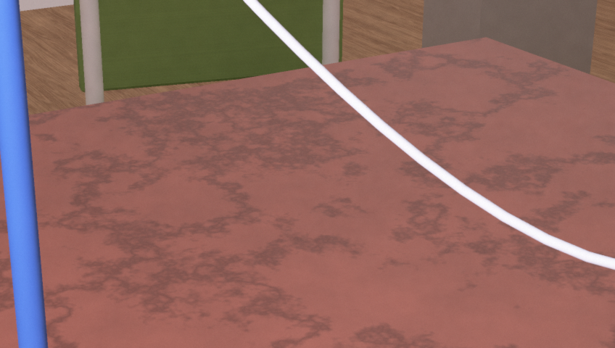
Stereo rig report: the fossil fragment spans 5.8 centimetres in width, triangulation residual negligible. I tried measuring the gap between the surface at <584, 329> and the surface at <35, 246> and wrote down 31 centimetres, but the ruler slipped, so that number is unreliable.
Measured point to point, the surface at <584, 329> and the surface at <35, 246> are 36 centimetres apart.
